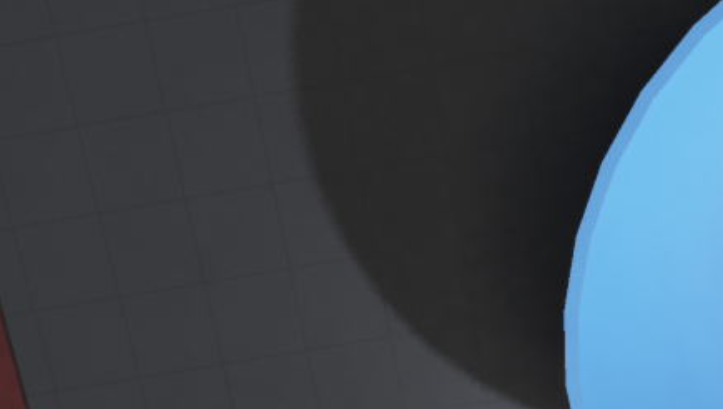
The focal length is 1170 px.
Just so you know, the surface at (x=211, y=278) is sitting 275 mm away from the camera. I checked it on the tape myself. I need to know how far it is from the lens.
275 mm
